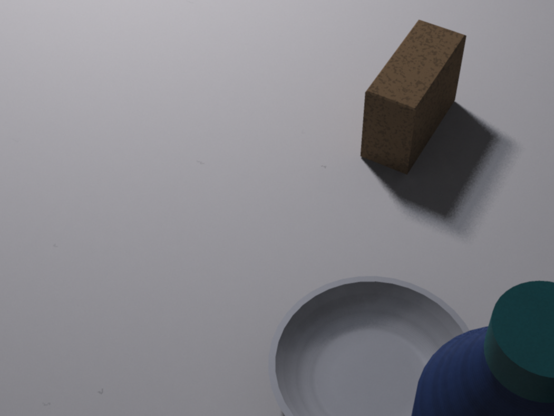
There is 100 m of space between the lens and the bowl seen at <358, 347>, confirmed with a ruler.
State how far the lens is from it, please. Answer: 100 m can't be right. It looks like about 0.411 m.
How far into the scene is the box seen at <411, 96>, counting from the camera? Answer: The depth is 0.451 m.
